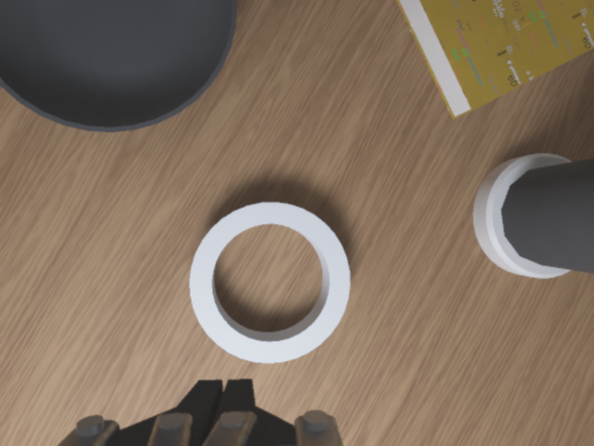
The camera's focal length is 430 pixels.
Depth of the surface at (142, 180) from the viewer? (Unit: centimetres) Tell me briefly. Approximately 28.6 cm.
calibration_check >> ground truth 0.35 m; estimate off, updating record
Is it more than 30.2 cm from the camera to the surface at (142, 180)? yes
